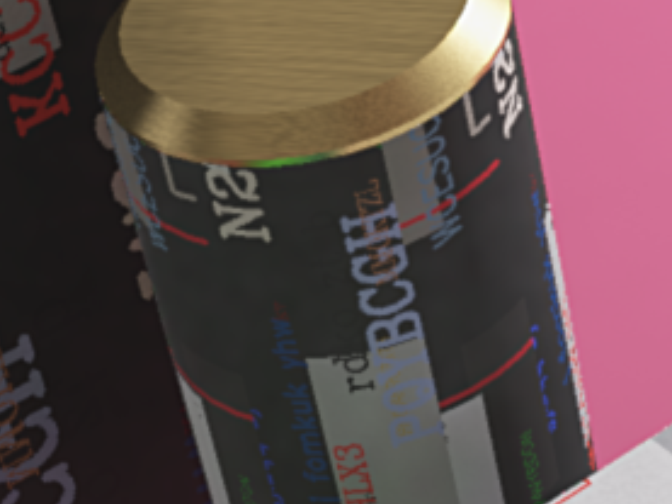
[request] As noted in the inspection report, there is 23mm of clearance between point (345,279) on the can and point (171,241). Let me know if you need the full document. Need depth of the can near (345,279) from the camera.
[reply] 423mm
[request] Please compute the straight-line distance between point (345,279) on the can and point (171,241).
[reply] 23mm
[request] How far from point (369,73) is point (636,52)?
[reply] 224mm
